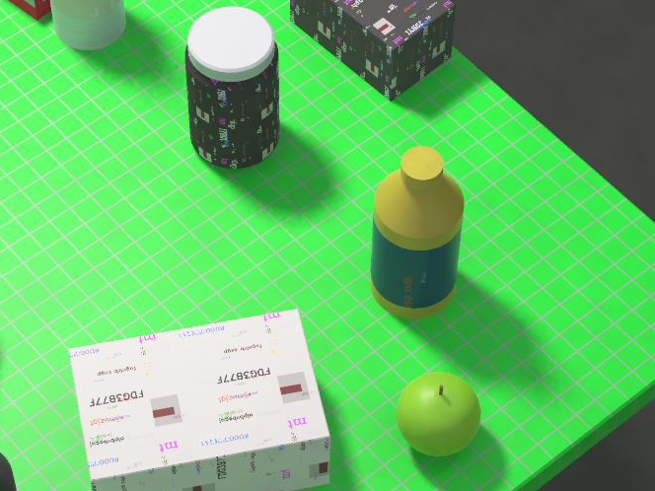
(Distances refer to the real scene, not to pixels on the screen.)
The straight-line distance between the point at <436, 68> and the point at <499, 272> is 0.21 m.
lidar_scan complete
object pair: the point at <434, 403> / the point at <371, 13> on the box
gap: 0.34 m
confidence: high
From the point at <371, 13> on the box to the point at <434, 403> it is 0.34 m.
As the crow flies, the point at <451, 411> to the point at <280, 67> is 0.36 m.
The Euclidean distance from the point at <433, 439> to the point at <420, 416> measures 0.02 m.
